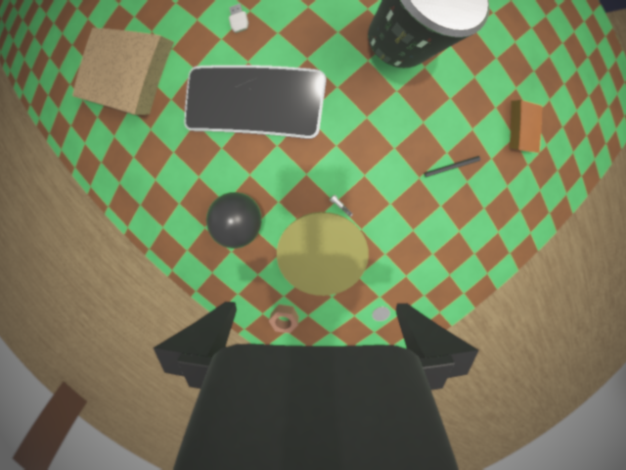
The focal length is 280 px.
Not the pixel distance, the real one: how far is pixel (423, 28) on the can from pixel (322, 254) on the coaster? Somewhere around 23.9 cm.
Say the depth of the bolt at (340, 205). That's 28.2 cm.
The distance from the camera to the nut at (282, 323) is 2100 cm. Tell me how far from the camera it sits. 2100 cm can't be right. It looks like about 34.4 cm.
